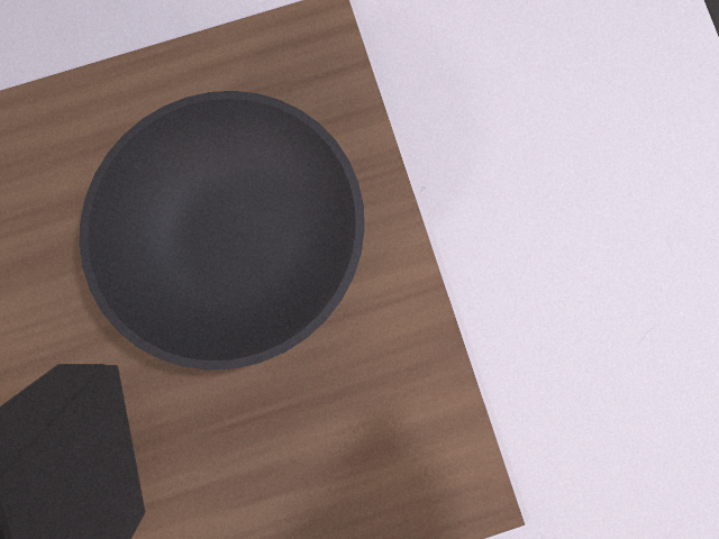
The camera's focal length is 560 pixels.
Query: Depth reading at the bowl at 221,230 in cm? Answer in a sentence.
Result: The z-distance from the camera to the bowl at 221,230 is 21.6 cm.
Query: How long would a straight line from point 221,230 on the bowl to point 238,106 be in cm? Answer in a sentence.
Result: The Euclidean distance from point 221,230 on the bowl to point 238,106 measures 4.6 cm.
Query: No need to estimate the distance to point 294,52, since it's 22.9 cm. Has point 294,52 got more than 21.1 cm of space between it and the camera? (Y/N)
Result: Y
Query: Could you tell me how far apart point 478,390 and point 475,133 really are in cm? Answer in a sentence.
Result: As the crow flies, point 478,390 to point 475,133 is 10 cm.
